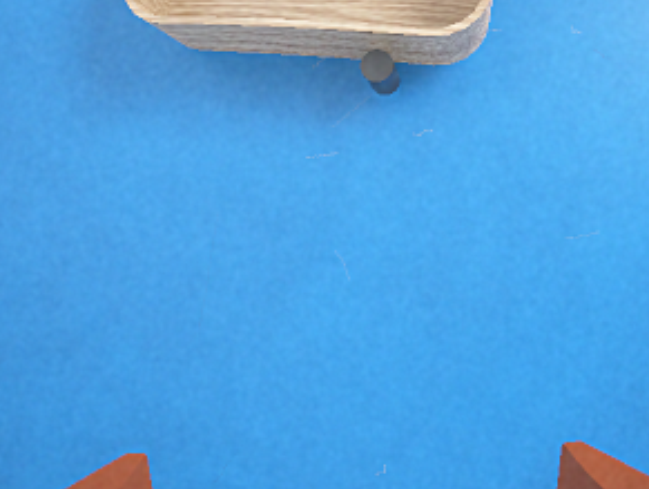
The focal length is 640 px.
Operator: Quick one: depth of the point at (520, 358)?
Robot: 29.6 cm
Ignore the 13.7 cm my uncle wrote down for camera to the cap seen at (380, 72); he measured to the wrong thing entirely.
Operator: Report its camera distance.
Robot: 27.5 cm
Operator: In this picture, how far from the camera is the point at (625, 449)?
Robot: 28.6 cm
